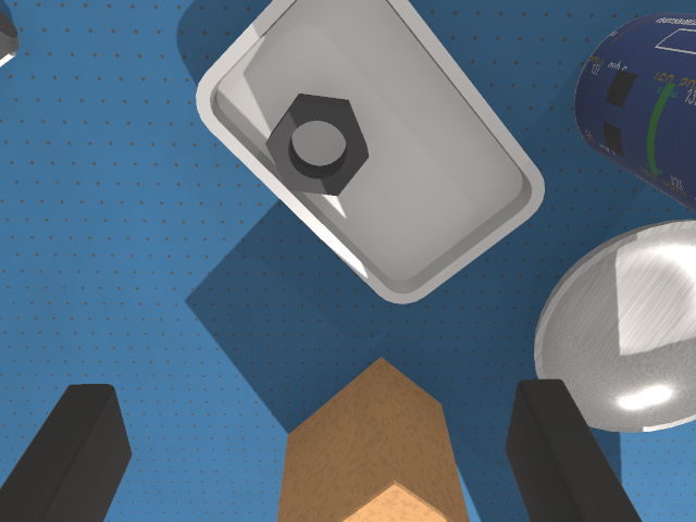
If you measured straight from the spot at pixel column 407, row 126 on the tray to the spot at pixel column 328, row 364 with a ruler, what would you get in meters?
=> That's roughly 0.119m.
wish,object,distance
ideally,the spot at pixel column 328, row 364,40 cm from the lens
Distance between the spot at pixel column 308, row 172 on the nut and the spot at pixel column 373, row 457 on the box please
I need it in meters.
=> Somewhere around 0.112m.
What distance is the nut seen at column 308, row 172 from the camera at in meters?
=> The nut seen at column 308, row 172 sits about 0.198m away.
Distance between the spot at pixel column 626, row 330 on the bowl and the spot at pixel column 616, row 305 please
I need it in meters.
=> About 0.016m apart.
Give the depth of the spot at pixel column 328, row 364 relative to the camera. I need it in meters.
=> Around 0.255m.
